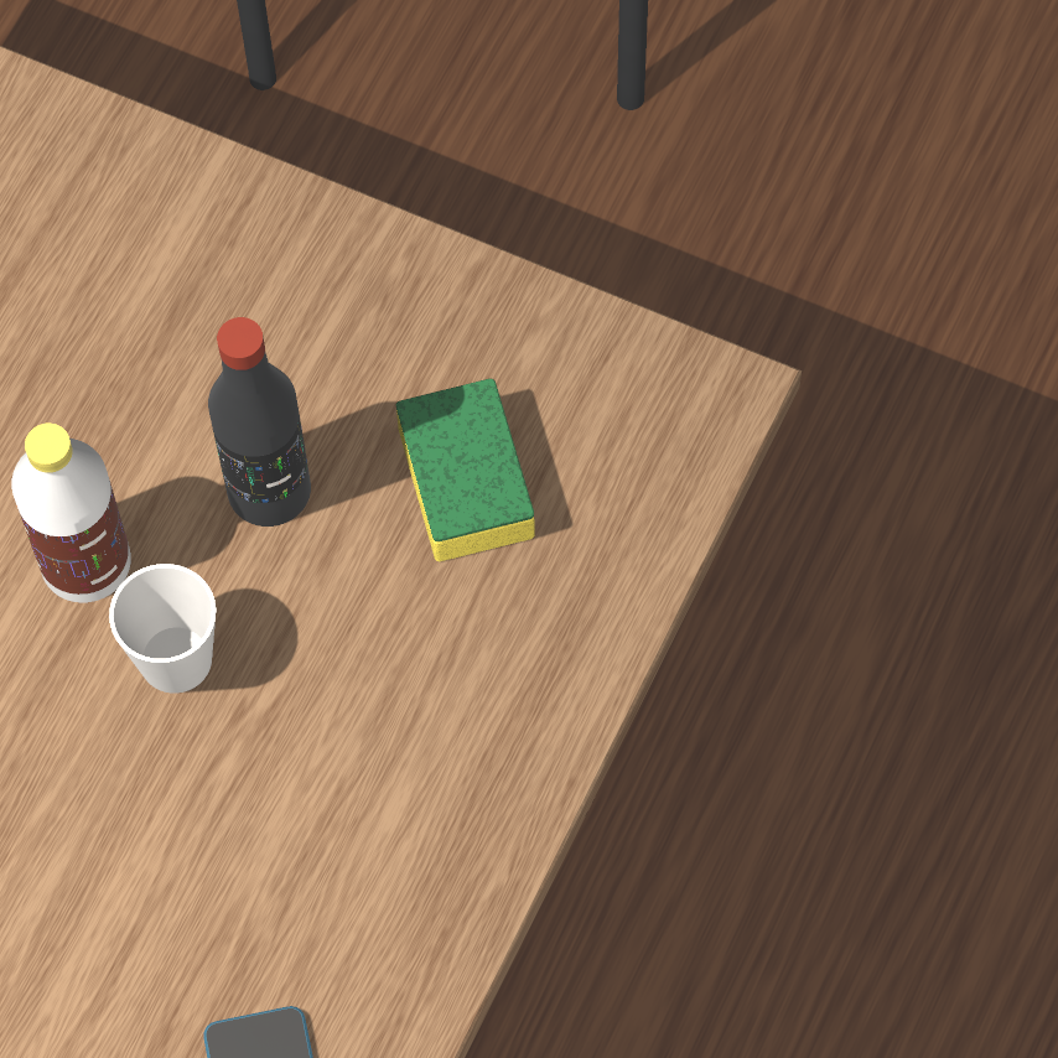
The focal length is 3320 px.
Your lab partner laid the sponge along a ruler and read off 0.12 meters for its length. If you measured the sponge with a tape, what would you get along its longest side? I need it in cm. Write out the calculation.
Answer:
Real span ≈ 12.0 cm (from the question)
There's nothing to calculate: the length is 12.0 cm.
